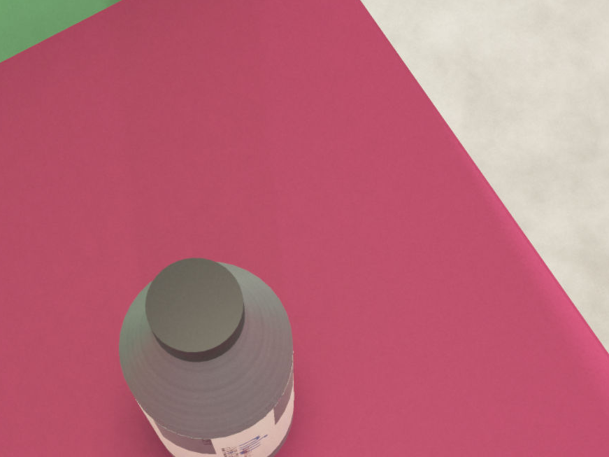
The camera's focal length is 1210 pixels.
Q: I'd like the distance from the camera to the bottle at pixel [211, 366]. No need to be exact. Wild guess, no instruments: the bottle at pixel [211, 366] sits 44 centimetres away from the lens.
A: roughly 38 centimetres
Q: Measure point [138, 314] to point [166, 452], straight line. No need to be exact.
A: roughly 13 centimetres
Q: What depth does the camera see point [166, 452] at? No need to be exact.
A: roughly 52 centimetres
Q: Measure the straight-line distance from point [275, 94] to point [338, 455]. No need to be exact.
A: roughly 17 centimetres
